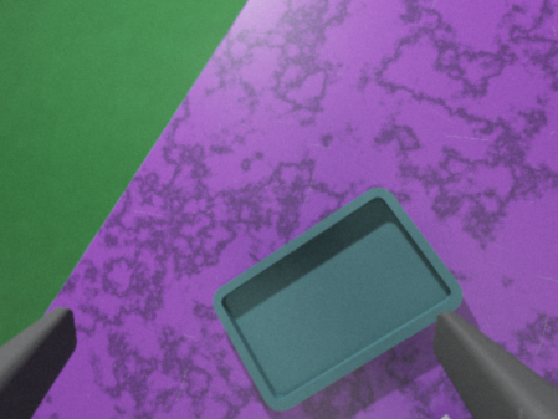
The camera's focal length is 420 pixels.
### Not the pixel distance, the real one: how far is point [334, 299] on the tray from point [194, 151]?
17.2 cm

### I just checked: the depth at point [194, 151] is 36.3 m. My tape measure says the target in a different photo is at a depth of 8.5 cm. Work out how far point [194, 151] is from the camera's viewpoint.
36.3 m can't be right. It looks like about 36.3 cm.

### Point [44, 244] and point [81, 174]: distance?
21.5 cm

